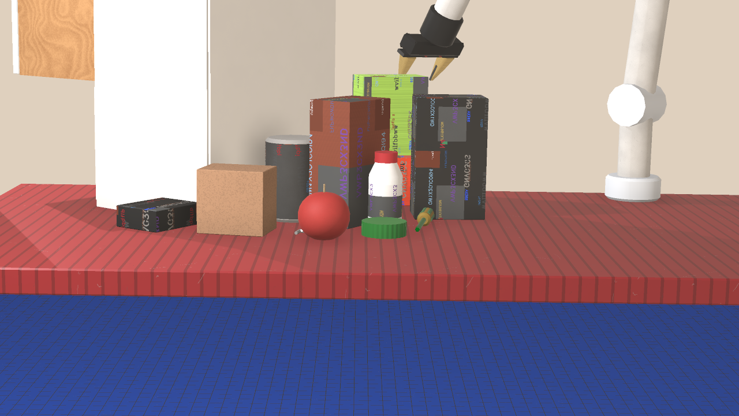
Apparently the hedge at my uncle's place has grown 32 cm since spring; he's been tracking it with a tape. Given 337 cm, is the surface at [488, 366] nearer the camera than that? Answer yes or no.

no

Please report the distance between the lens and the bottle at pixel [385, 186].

approx. 169 cm

